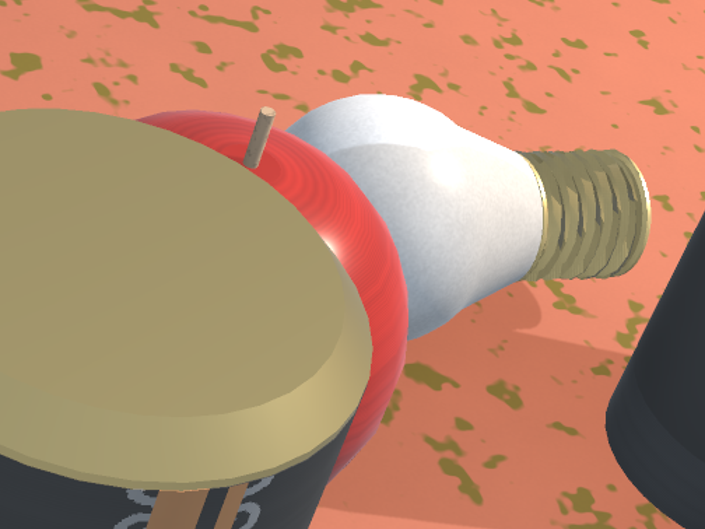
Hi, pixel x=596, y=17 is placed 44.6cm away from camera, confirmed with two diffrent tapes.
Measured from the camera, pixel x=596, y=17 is 44.6cm away.
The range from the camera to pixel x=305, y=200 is 27.8cm.
